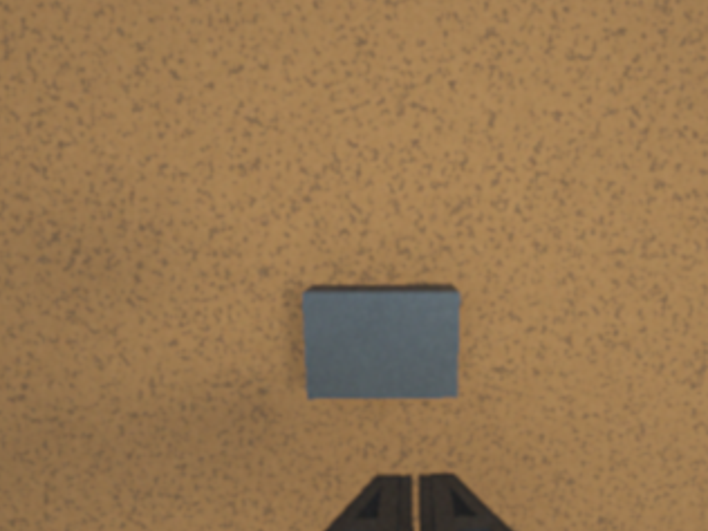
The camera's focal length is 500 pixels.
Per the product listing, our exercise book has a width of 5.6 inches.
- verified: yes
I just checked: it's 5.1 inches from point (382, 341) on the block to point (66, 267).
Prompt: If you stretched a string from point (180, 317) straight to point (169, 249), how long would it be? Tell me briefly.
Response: Straight line: 1.1 inches.

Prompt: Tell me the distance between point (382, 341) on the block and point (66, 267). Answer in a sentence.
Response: You said it's 5.1 inches.

